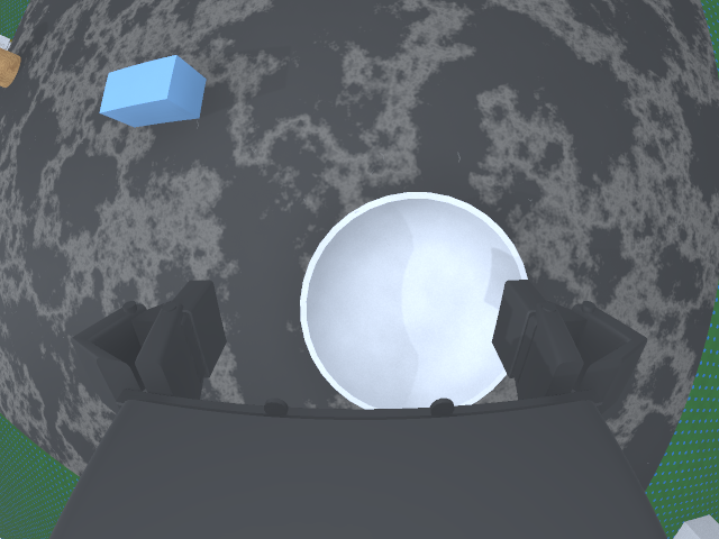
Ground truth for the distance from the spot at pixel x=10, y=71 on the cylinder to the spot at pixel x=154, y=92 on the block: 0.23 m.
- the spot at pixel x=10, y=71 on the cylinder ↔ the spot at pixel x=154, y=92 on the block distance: 0.23 m.
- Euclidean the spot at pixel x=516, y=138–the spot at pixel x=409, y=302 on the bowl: 0.087 m.
